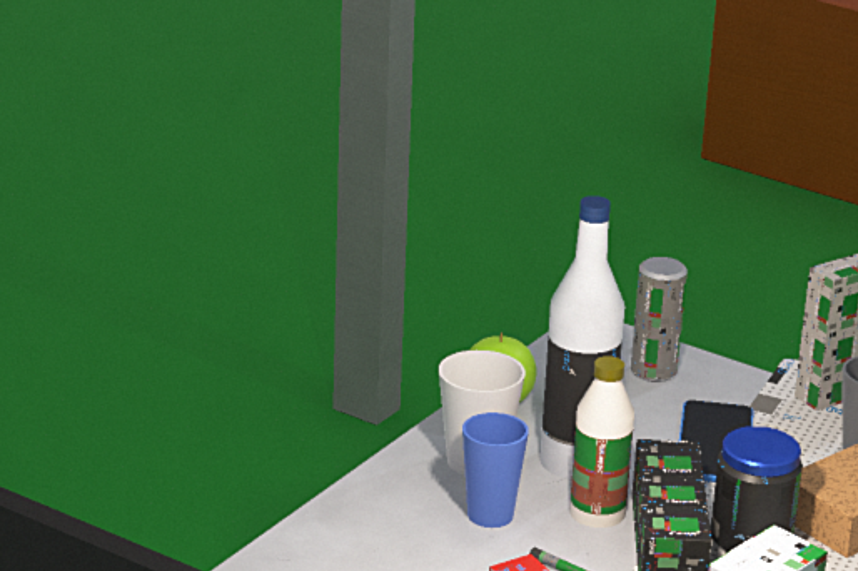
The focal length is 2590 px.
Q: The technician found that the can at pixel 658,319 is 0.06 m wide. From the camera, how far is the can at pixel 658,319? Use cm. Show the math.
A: Real size = 6.0 cm, as given
Edges: (634, 317), (681, 321)
Size in pixels = sqrt((681 - 634)**2 + (321 - 317)**2) = 47 px
Distance = focal length * real size / size in pixels = 2590 * 6.0 / 47 = 330.6 cm
